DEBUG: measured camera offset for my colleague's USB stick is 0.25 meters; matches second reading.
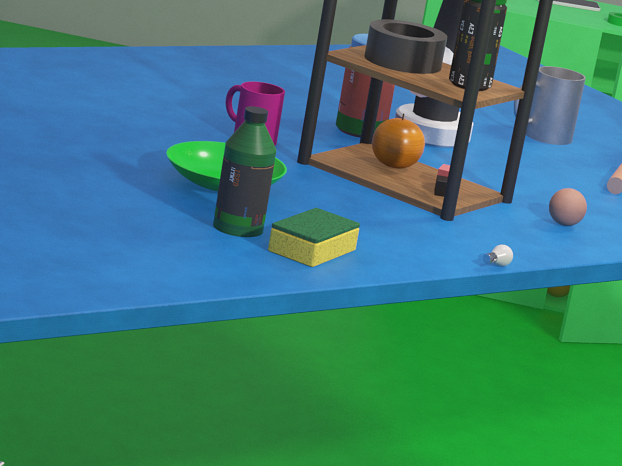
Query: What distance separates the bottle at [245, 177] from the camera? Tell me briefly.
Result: Relative to the camera, the bottle at [245, 177] sits at a depth of 2.58 meters.
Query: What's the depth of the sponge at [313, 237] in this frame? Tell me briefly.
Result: The z-distance from the camera to the sponge at [313, 237] is 2.54 meters.
